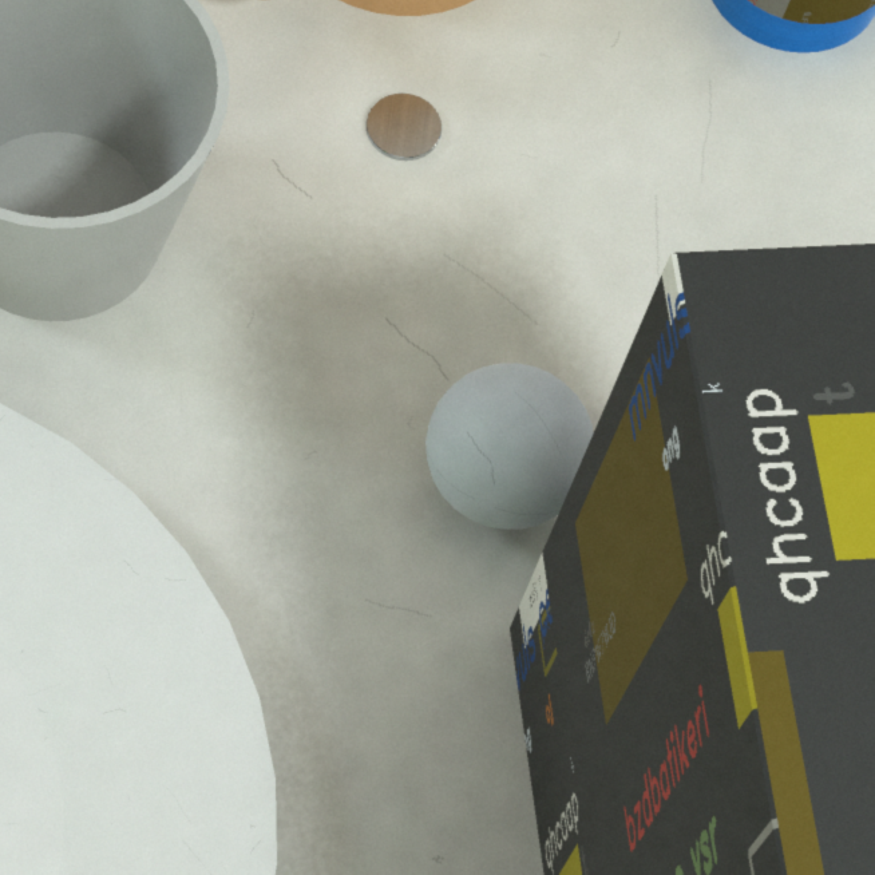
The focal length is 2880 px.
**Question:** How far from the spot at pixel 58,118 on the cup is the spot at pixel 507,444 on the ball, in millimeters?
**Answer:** 162 millimetres.

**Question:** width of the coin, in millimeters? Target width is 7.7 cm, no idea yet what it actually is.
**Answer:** 21 millimetres.

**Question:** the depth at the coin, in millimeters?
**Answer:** 807 millimetres.

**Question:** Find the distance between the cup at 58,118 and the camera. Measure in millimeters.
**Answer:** 799 millimetres.

